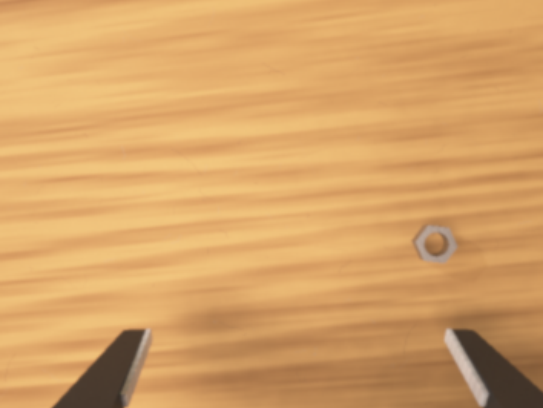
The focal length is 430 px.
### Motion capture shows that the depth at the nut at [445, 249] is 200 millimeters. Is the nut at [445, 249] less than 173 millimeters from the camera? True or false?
false

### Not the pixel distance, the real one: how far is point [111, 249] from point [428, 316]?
roughly 161 millimeters

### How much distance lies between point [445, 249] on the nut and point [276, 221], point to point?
roughly 81 millimeters

